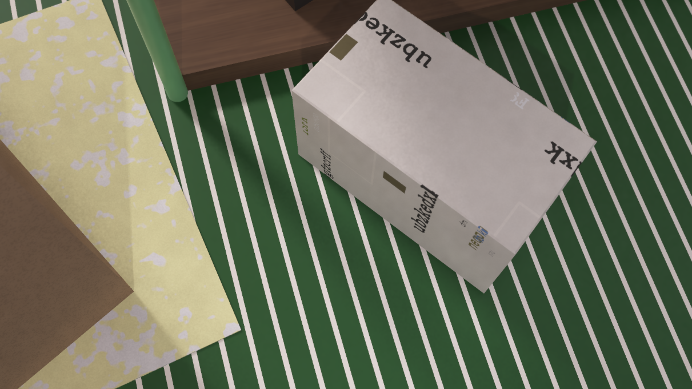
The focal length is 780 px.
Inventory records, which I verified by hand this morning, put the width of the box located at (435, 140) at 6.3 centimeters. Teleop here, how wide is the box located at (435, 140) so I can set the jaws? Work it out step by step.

Physical size: about 6.3 cm (from the question)
No estimate is needed, so the answer is 6.3 cm.
